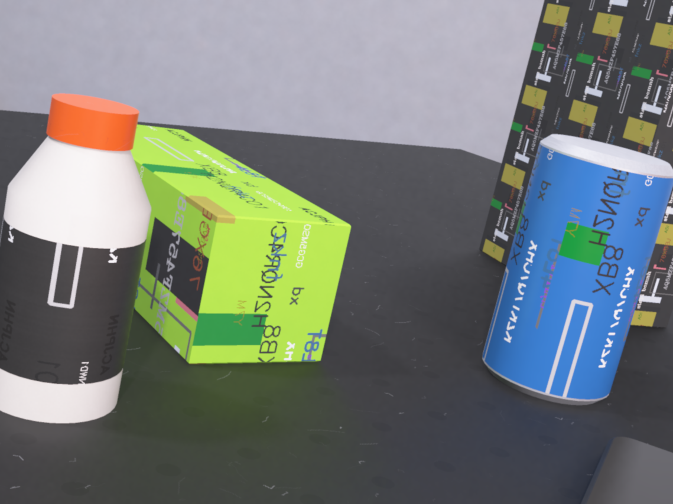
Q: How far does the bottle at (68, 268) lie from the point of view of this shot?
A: I'd estimate 13.7 in.
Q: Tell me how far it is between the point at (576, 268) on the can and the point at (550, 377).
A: I get 2.1 in.
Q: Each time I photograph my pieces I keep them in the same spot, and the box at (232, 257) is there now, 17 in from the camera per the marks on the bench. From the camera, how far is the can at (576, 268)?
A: The depth is 18.6 in.
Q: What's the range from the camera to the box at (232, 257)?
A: The camera is 17 in from the box at (232, 257).
